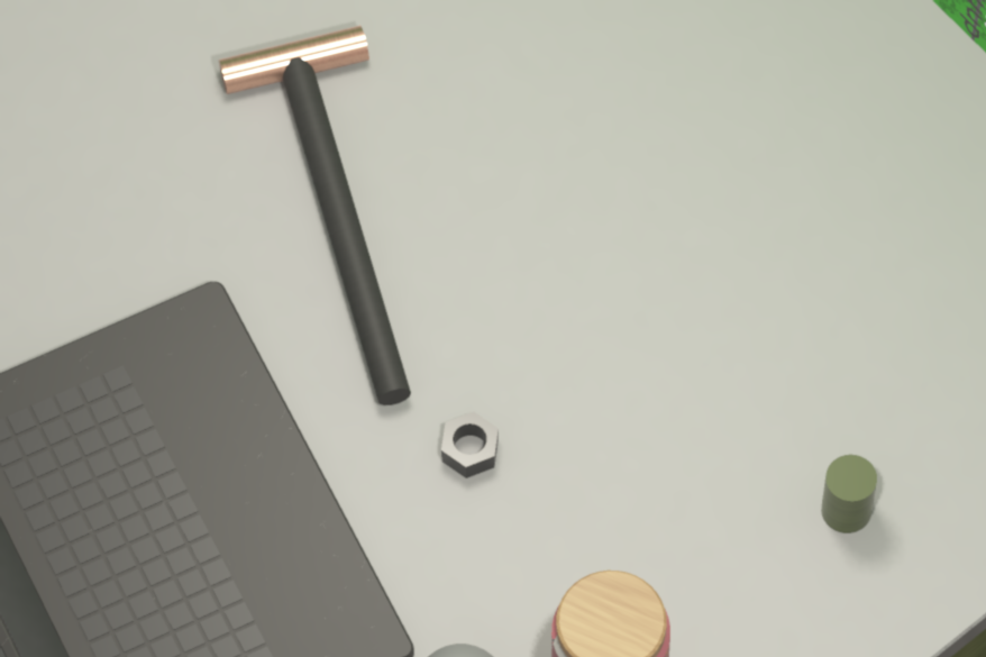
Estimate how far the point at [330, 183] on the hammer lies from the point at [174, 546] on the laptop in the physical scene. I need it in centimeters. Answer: Roughly 31 centimetres.
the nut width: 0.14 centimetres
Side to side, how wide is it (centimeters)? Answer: That 0.14 centimetres doesn't fit this picture. I'd estimate 4 centimetres.
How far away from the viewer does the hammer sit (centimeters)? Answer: Estimated at 323 centimetres.
